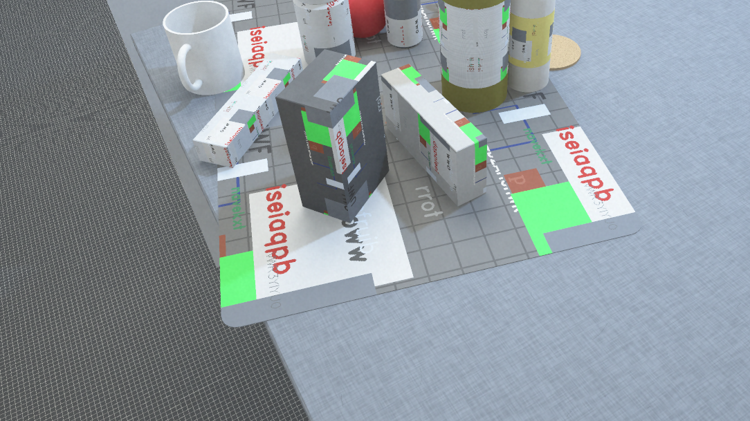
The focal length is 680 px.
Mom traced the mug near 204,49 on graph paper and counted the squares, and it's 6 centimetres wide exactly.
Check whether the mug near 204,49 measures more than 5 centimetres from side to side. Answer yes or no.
Yes
